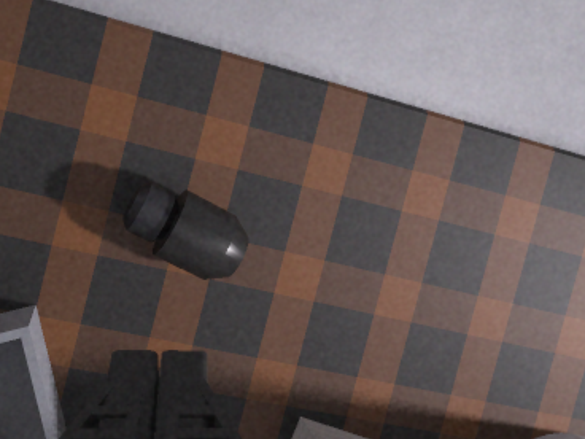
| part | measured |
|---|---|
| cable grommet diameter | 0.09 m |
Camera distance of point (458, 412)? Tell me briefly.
The camera is 0.264 m from point (458, 412).
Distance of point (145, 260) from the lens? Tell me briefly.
I'd estimate 0.219 m.
